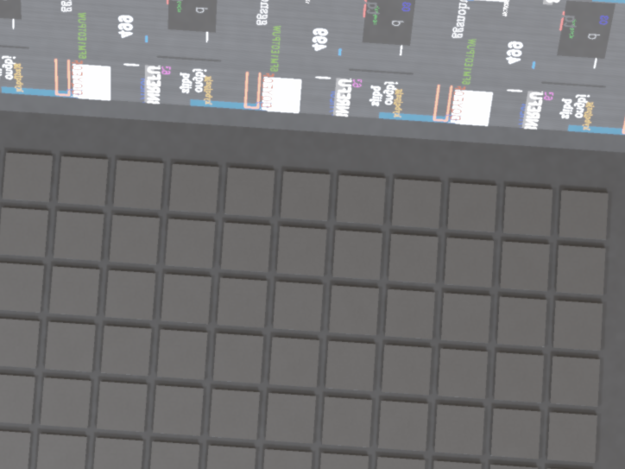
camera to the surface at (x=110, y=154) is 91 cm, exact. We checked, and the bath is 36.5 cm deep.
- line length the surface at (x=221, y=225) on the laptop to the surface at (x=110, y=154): 4.2 cm
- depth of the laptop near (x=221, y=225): 90.7 cm
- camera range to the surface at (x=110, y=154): 91 cm
